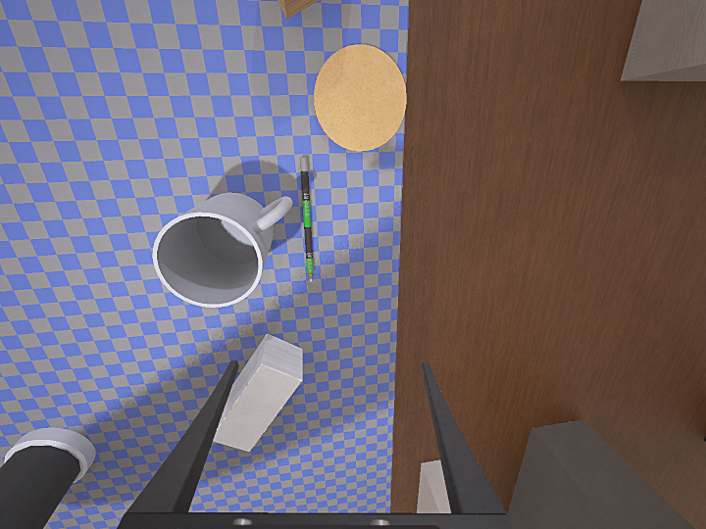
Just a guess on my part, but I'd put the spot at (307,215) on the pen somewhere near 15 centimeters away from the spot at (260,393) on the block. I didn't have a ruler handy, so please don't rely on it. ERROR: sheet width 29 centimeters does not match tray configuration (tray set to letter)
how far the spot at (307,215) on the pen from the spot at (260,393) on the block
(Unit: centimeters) Around 21.2 centimetres
